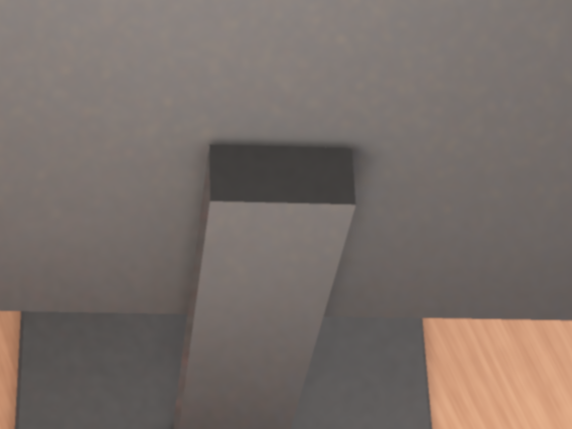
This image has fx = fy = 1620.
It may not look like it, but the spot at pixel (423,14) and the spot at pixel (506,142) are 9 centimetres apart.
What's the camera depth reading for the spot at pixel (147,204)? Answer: approx. 64 centimetres
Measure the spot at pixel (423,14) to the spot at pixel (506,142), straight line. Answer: 9 centimetres
